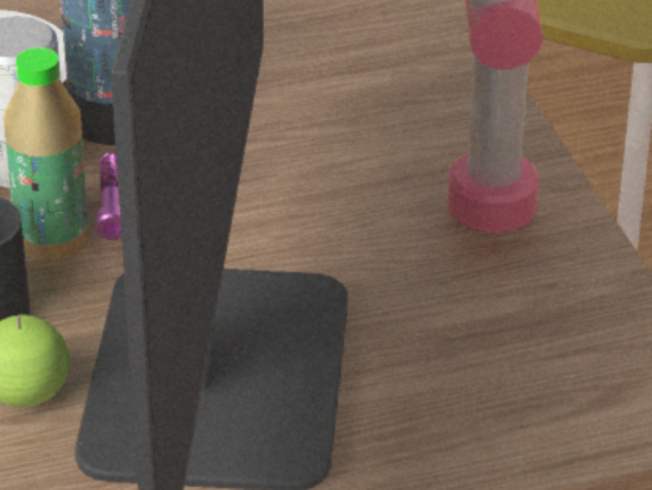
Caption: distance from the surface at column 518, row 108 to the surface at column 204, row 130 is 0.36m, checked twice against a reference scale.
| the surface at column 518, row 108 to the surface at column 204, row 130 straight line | 0.36m |
